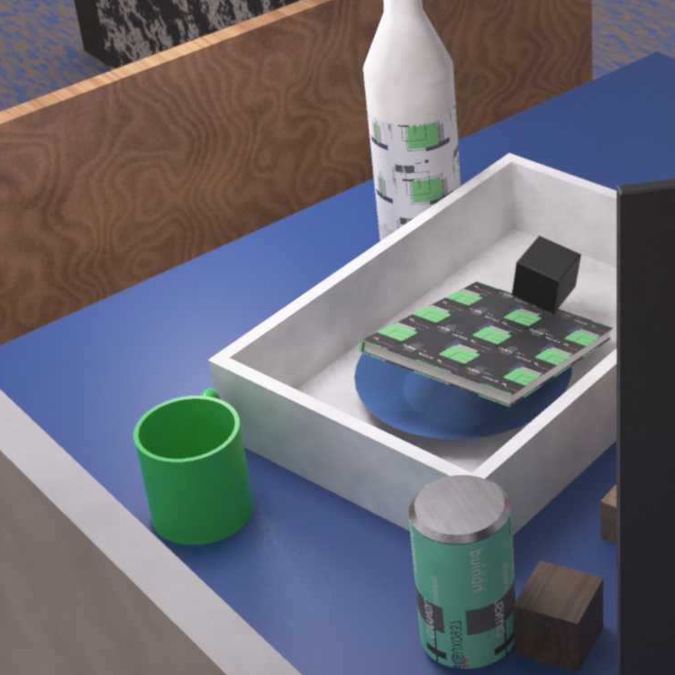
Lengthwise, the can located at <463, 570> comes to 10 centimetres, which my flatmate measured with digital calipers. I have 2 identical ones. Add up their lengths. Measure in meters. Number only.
0.2
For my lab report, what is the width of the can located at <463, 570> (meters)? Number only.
0.048
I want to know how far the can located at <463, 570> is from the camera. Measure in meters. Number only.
0.824
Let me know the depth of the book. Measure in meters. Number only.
1.013
